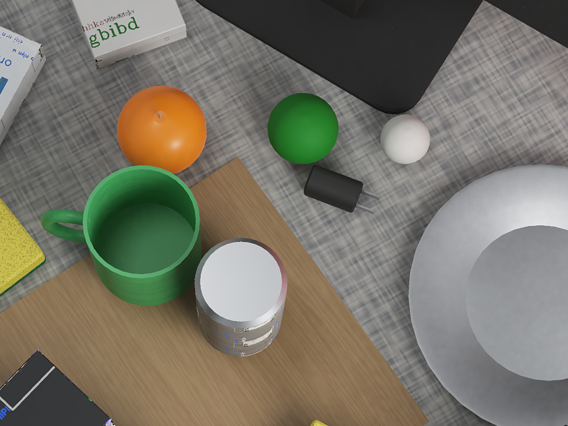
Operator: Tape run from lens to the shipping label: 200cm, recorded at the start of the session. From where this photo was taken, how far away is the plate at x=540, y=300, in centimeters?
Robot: Somewhere near 121cm.
